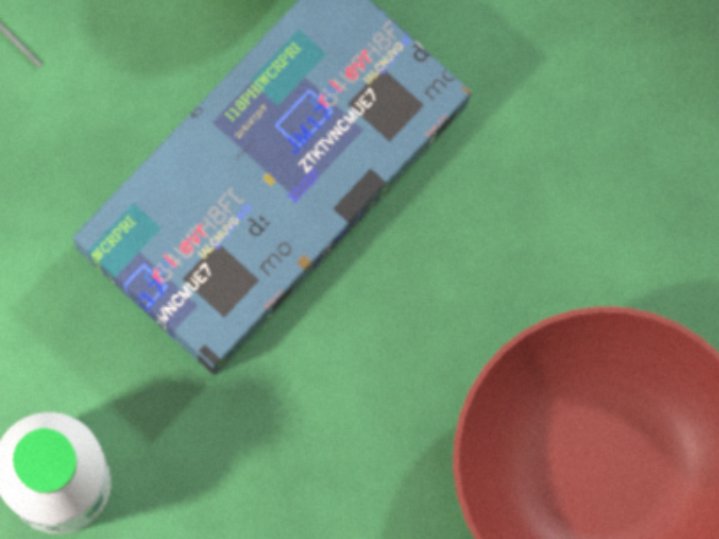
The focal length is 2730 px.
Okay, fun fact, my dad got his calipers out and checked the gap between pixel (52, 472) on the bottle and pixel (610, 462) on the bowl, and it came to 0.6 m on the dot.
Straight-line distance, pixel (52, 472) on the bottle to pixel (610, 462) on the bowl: 0.6 m.
